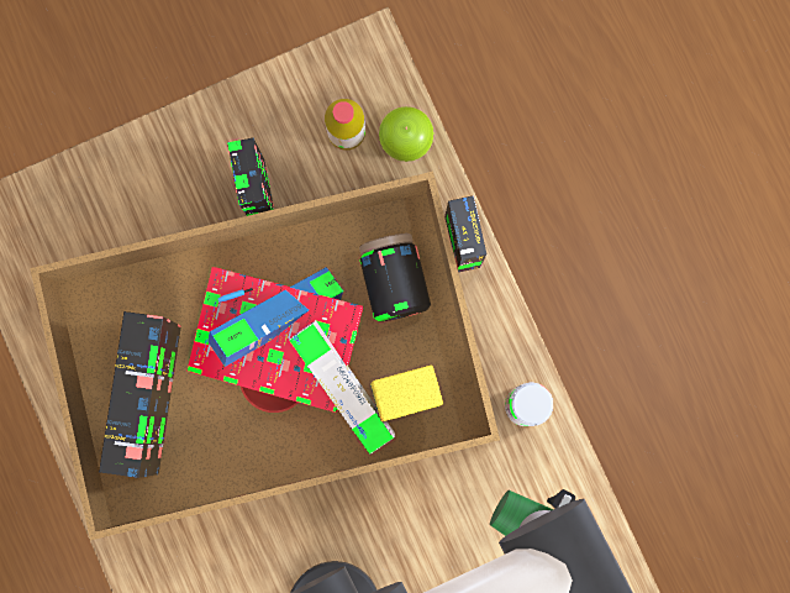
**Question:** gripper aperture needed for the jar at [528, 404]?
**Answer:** approximately 0.07 m

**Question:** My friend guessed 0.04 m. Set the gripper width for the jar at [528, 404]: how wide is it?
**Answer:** approximately 0.07 m

